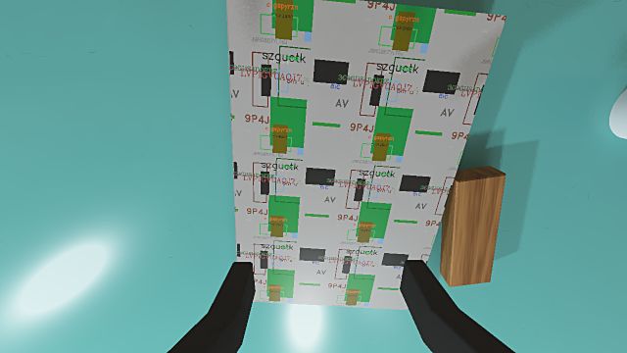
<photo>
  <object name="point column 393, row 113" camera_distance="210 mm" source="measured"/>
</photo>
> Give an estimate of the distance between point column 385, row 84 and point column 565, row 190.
about 242 mm
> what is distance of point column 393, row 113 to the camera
210 mm
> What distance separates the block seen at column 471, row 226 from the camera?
about 251 mm
